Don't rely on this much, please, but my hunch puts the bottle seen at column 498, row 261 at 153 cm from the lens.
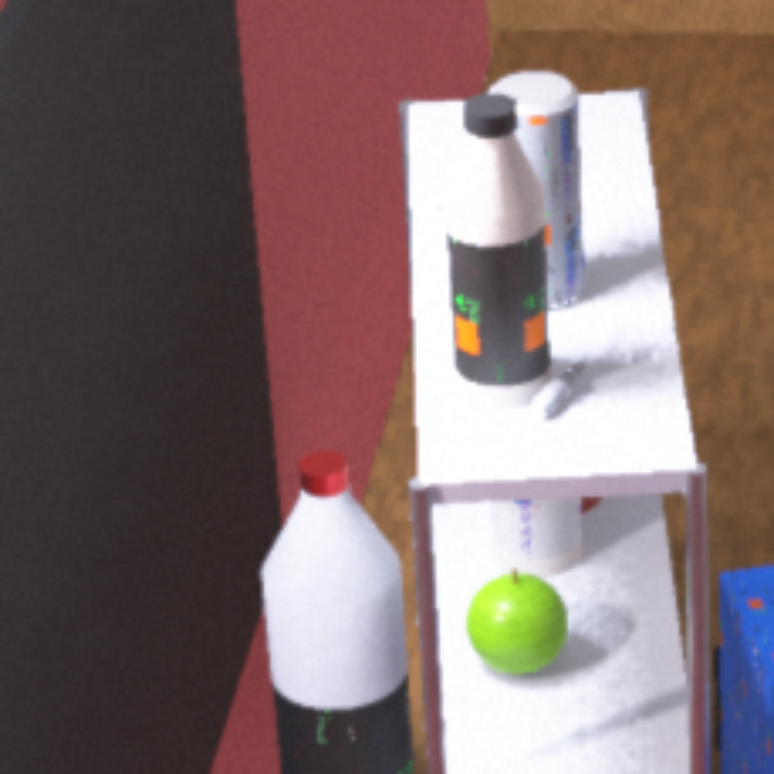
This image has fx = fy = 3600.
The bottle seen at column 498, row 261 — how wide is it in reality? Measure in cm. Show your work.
Depth ≈ 199.1 cm
Opposite edges: (447, 253), (545, 248)
Span in pixels = sqrt((545 - 447)^2 + (253 - 248)^2) = 98 px
True span = depth * span in pixels / focal length = 199.1 * 98 / 3600 = 5.4 cm
